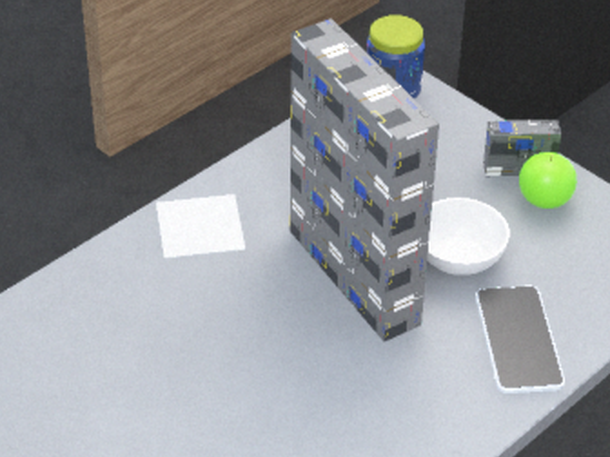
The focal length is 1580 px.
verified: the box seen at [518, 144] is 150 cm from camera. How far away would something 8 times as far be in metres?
12 metres
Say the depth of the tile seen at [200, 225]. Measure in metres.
around 1.47 metres
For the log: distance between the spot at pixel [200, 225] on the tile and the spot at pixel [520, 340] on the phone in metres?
around 0.32 metres
